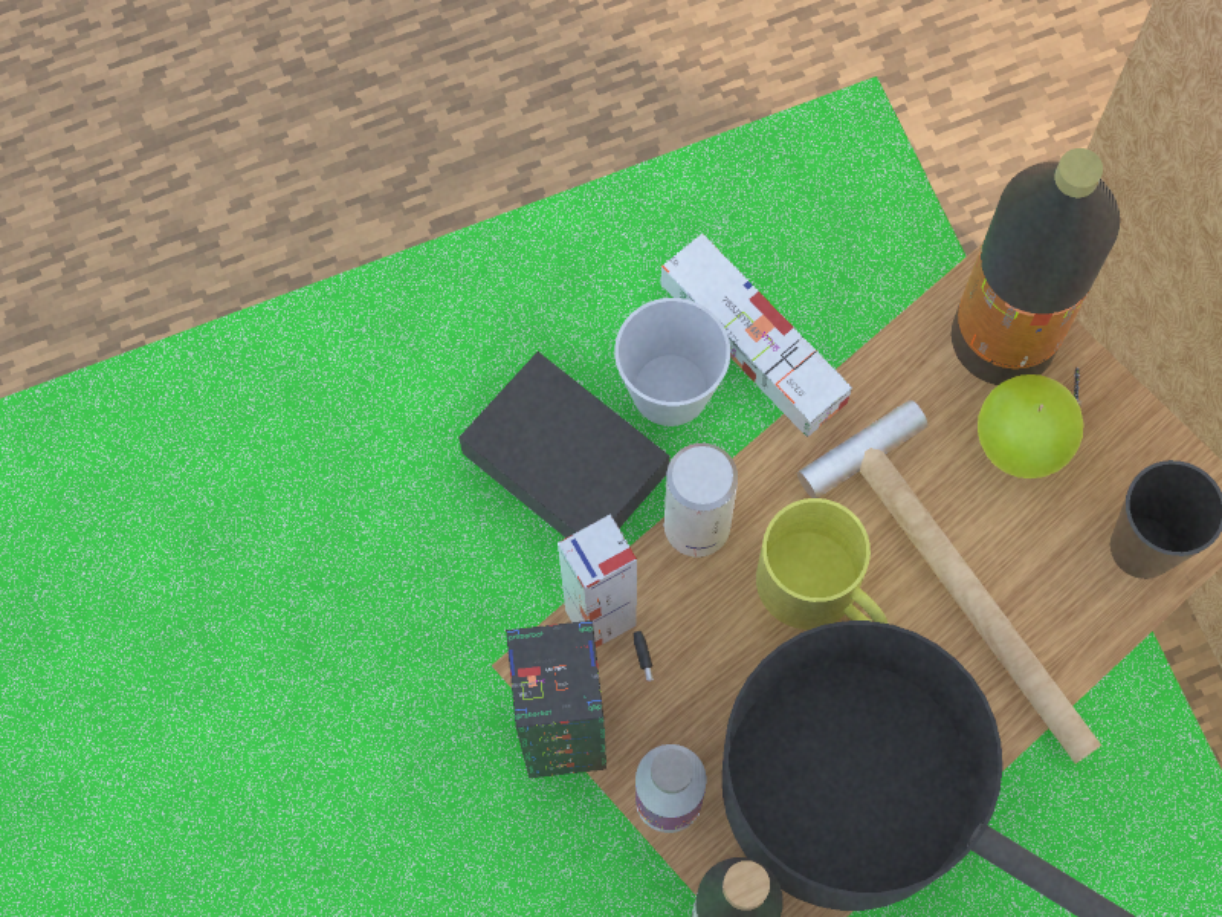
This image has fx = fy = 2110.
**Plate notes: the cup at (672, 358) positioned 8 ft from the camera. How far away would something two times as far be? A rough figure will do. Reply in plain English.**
It works out to 16 ft.

